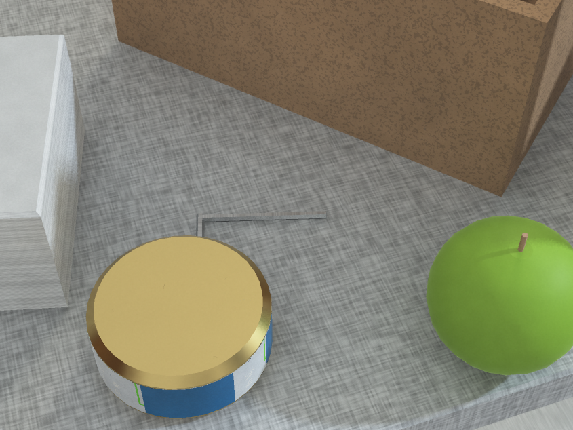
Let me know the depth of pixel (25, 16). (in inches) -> It's 24.7 inches away.
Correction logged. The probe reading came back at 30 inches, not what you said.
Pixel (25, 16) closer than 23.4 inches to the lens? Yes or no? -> No
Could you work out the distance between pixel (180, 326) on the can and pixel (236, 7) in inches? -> Straight line: 9.3 inches.
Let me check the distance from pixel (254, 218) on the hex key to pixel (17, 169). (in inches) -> I get 6.2 inches.
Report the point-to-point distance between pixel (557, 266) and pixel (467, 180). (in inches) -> I get 6 inches.
